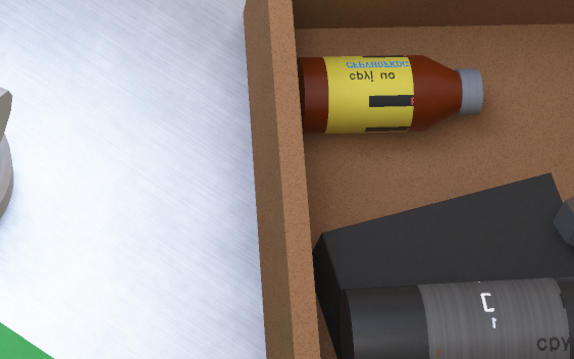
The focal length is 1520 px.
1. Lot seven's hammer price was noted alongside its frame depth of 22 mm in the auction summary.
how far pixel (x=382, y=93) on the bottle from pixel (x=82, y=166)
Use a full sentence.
As the crow flies, pixel (x=382, y=93) on the bottle to pixel (x=82, y=166) is 195 mm.
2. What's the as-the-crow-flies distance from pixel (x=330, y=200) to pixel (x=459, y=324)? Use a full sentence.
The straight-line distance between pixel (x=330, y=200) and pixel (x=459, y=324) is 175 mm.
